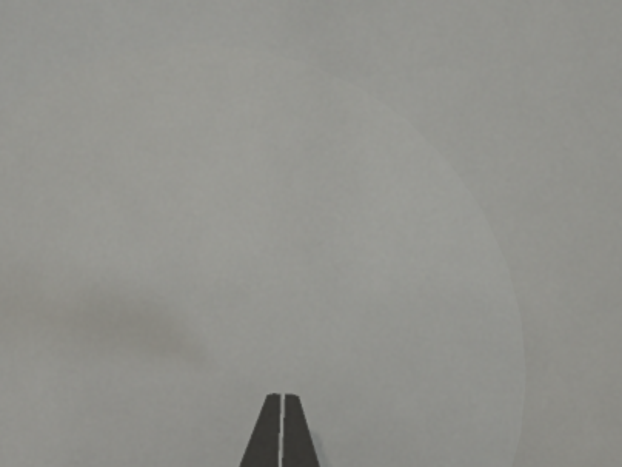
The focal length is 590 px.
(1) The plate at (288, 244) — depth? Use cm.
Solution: 13.8 centimetres.
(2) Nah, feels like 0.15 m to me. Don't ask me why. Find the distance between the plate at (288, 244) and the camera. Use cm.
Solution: 13.8 centimetres.
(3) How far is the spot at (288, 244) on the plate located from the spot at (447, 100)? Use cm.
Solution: 4.8 centimetres.
